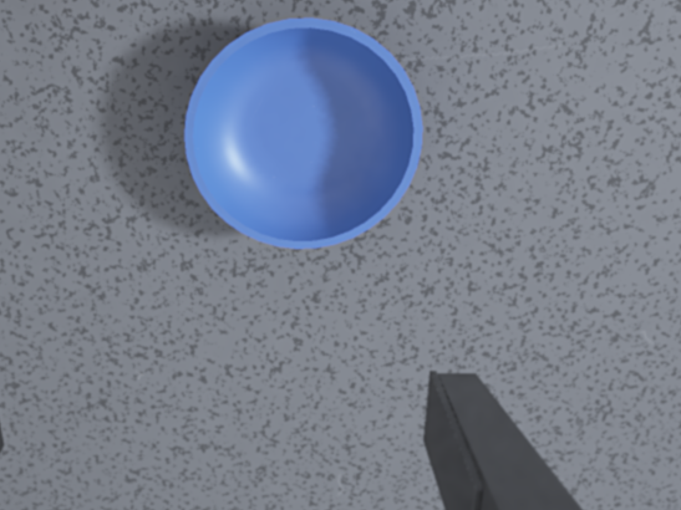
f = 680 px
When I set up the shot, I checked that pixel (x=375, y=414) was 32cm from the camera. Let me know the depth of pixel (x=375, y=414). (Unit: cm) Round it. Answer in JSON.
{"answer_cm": 32}

